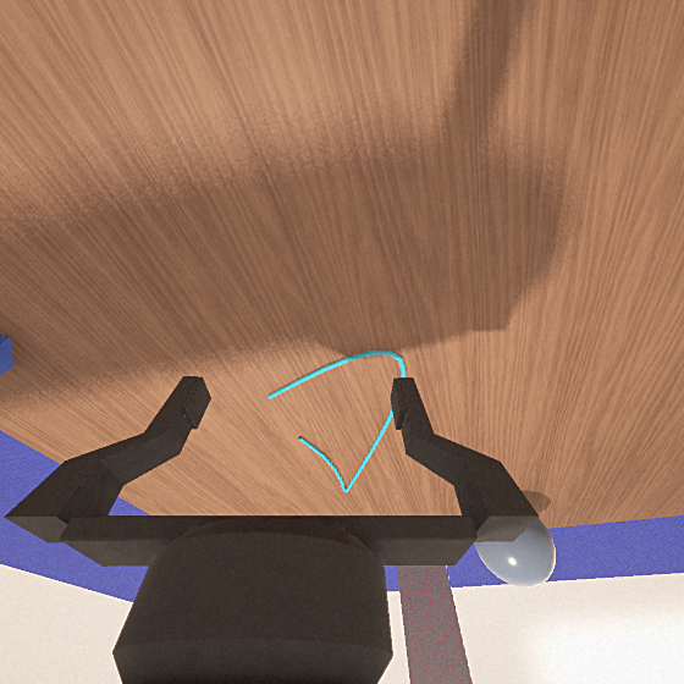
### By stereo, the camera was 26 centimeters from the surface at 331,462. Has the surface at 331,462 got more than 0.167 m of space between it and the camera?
Yes

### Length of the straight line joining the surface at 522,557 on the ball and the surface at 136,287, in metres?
0.356

